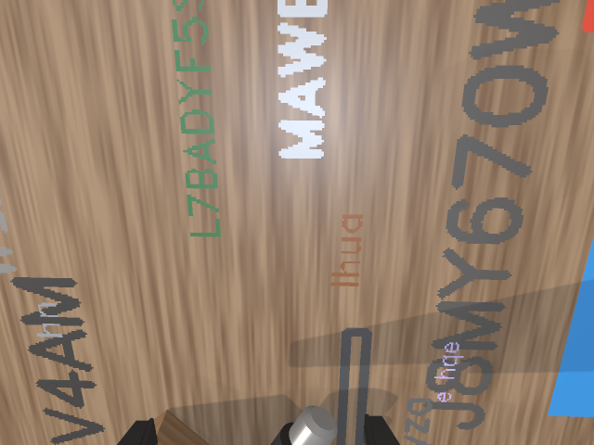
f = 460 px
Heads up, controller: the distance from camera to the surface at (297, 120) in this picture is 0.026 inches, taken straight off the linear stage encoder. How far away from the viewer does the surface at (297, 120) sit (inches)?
Roughly 5.1 inches. The 0.026 inches figure must have the wrong number or unit.

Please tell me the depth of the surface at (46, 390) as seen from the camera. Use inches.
6.7 inches

